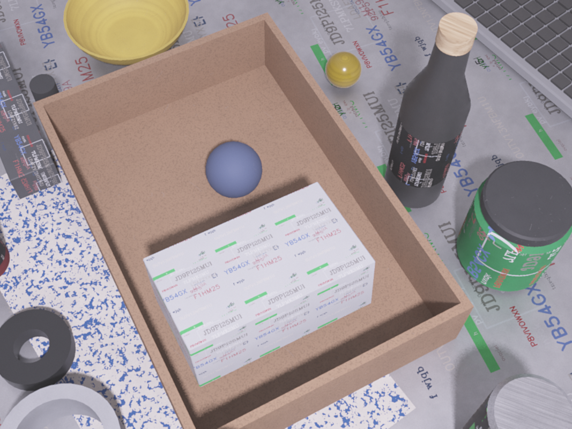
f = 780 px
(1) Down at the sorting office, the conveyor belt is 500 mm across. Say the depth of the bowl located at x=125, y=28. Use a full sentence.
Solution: Relative to the camera, the bowl located at x=125, y=28 sits at a depth of 912 mm.
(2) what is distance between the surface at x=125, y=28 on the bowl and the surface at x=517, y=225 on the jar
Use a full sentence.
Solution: From the surface at x=125, y=28 on the bowl to the surface at x=517, y=225 on the jar it is 507 mm.
